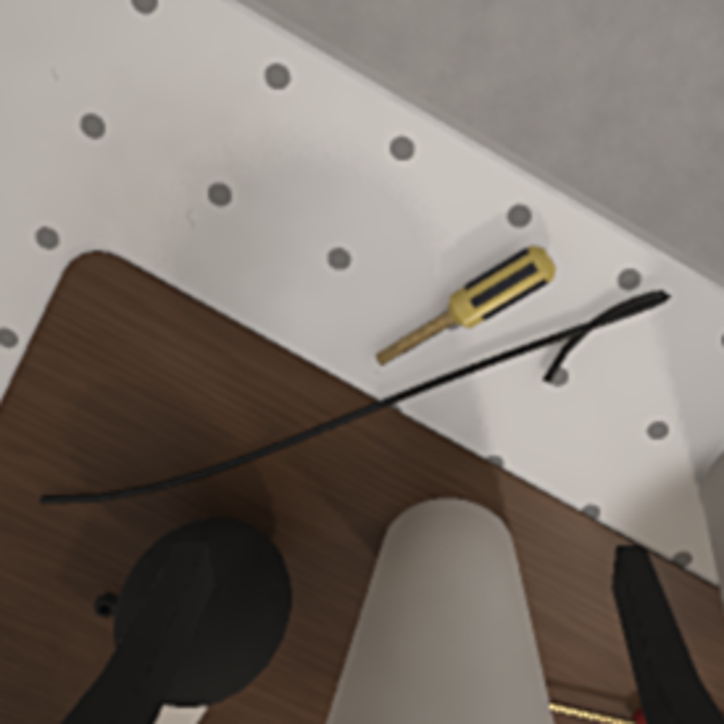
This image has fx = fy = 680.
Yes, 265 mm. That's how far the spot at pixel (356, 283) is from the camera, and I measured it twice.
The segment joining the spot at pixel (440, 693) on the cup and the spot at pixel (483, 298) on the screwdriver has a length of 122 mm.
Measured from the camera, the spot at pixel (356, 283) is 265 mm away.
